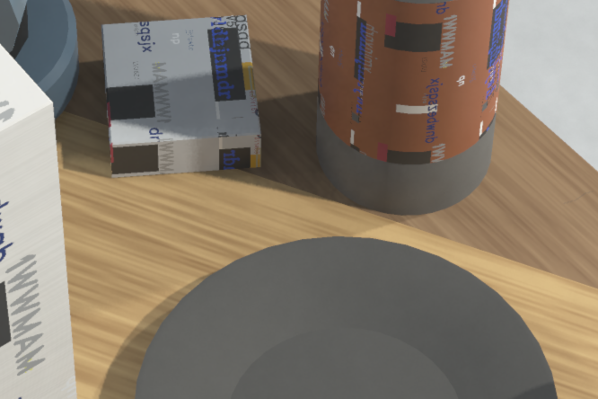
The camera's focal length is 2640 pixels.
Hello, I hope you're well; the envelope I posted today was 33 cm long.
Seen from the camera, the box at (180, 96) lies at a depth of 130 cm.
